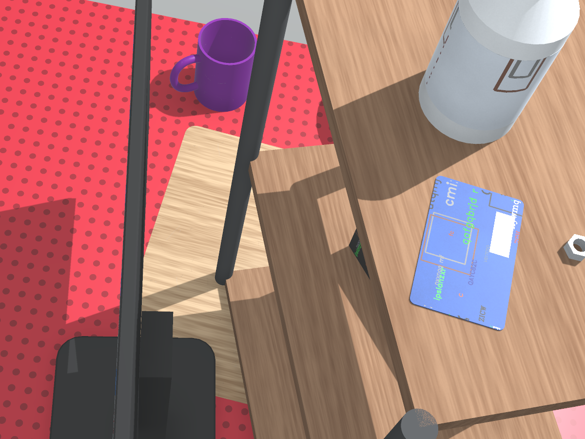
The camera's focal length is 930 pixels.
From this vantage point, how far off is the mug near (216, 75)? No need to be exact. around 1.12 metres
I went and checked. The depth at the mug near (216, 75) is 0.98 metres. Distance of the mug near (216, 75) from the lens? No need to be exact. 0.98 metres
